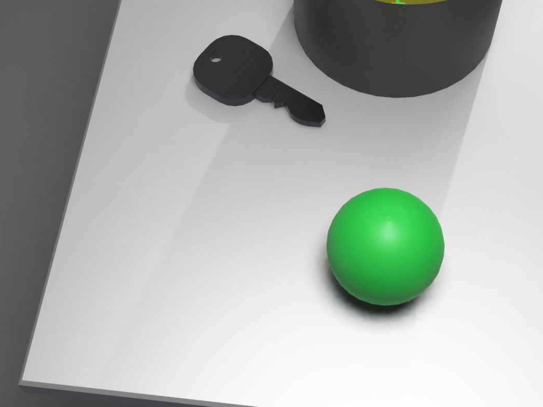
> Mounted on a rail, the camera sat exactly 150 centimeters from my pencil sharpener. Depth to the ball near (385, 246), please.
22 centimeters
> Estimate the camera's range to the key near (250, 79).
27.3 centimeters
